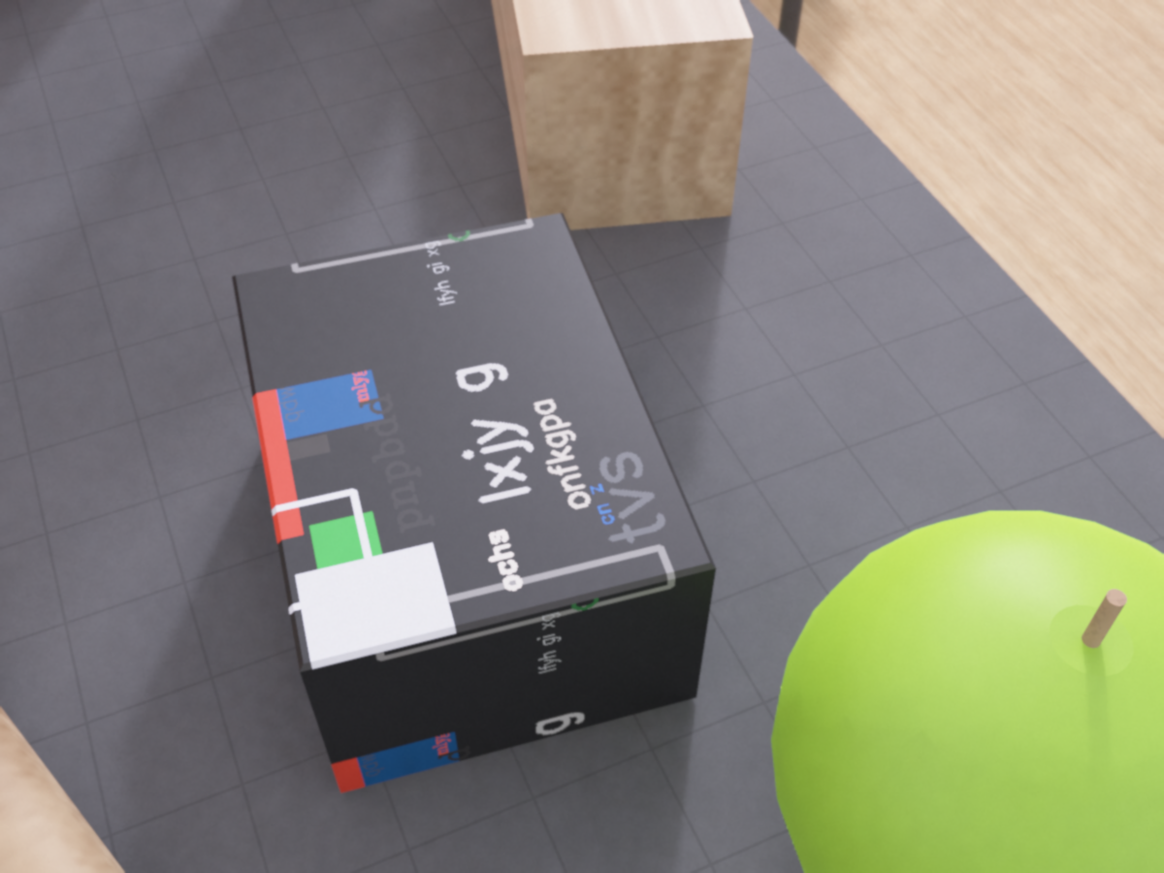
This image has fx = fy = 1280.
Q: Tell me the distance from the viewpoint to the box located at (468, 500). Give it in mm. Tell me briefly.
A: 209mm from the camera.
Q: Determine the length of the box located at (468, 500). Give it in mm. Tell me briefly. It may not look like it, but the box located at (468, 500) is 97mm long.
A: 97mm end to end.
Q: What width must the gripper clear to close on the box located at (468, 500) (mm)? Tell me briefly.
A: 65mm wide.
